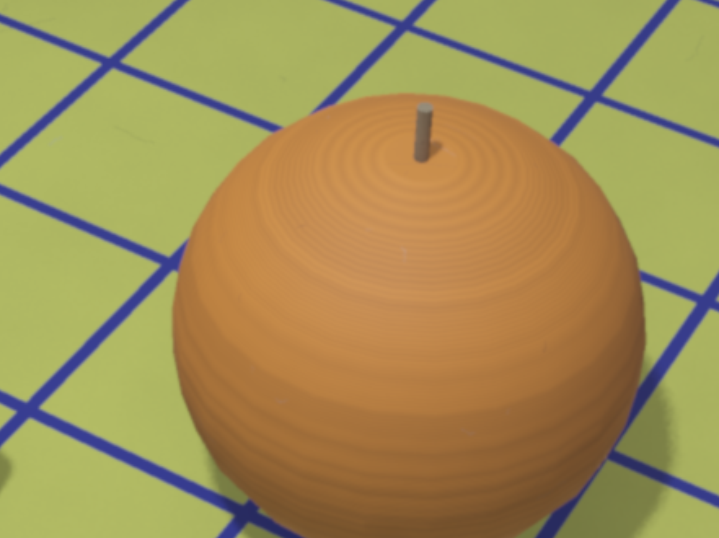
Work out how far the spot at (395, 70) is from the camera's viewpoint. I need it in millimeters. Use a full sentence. The scene depth at the spot at (395, 70) is 487mm.
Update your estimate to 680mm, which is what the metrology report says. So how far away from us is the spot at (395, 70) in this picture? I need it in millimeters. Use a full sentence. In camera coordinates, the spot at (395, 70) has a depth of 680mm.
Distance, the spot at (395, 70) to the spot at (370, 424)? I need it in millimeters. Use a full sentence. The straight-line distance between the spot at (395, 70) and the spot at (370, 424) is 229mm.
